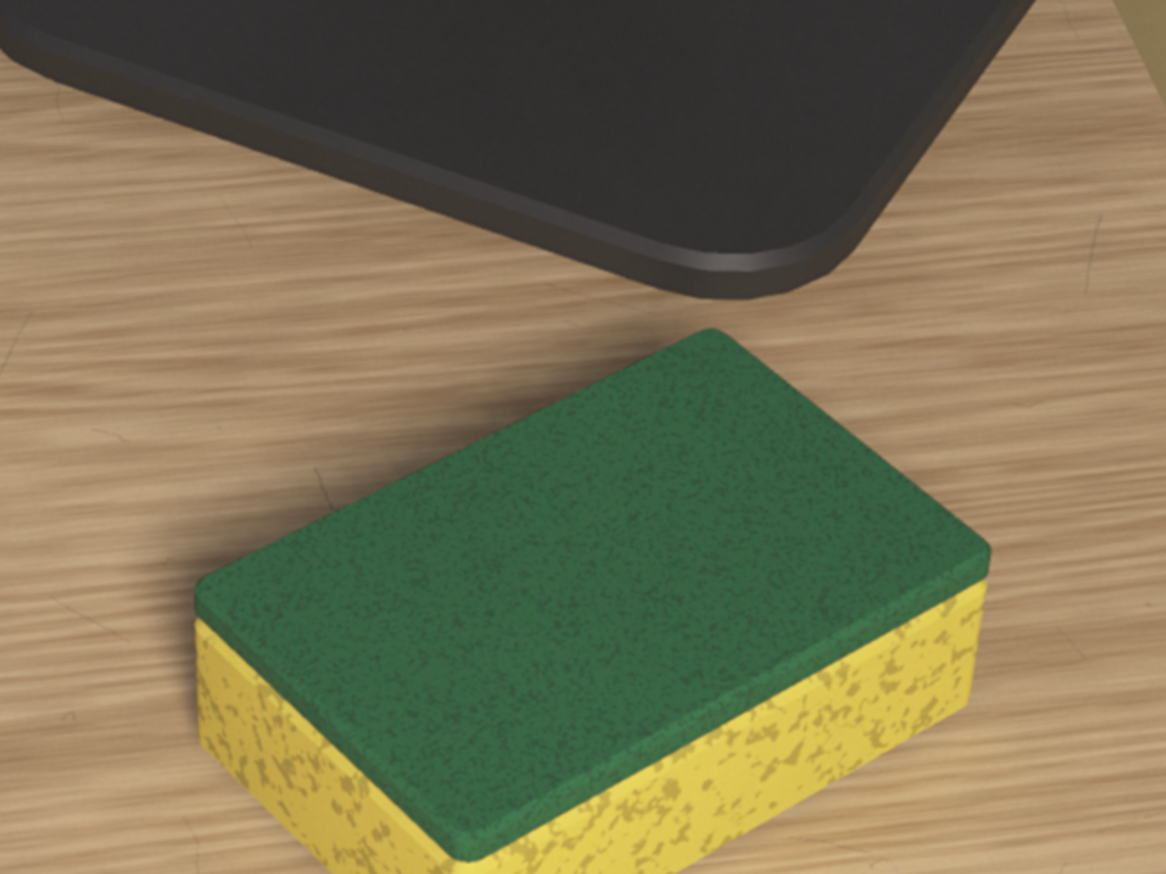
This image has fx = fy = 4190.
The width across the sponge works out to 7.2 cm.
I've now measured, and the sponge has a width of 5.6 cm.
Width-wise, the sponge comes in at 5.6 cm.
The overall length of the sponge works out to 8.3 cm.
